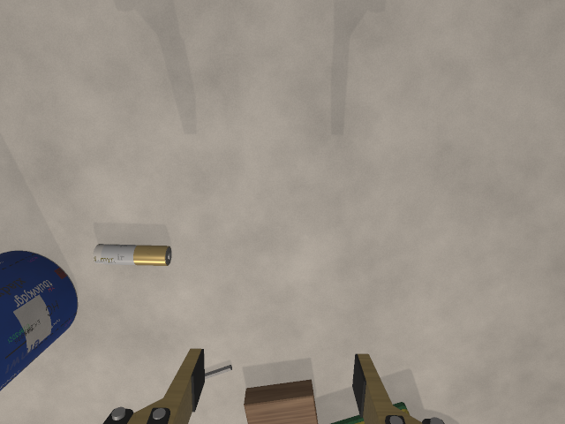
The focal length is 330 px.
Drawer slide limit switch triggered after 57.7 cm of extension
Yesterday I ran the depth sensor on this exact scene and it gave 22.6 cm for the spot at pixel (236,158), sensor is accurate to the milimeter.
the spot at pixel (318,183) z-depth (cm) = 23
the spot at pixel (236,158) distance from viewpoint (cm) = 22.6
